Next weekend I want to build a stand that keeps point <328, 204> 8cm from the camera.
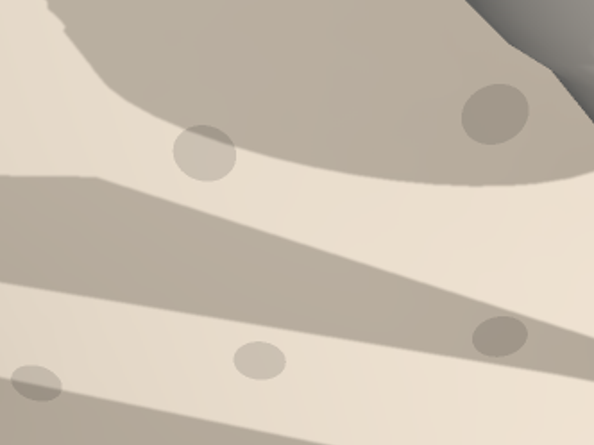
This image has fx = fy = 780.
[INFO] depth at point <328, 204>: 9cm
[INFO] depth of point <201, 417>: 11cm
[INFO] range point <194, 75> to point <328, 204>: 2cm
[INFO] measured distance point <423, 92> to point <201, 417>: 6cm
